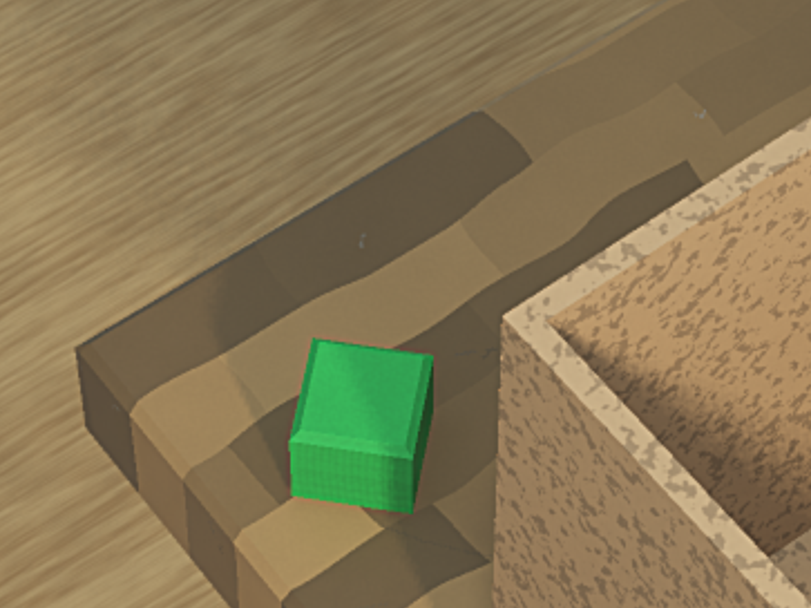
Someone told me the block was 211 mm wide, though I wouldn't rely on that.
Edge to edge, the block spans 23 mm.
